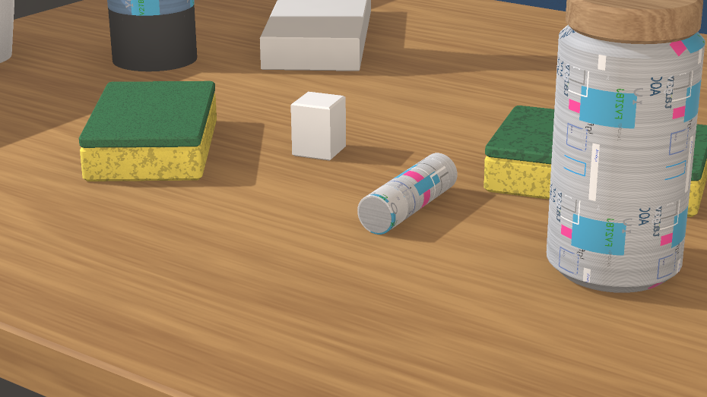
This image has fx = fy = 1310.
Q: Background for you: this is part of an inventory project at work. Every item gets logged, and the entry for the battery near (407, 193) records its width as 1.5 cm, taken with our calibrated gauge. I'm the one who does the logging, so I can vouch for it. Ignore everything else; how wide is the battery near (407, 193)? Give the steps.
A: Actual span = 1.5 cm (as stated)
Answer: 1.5 cm
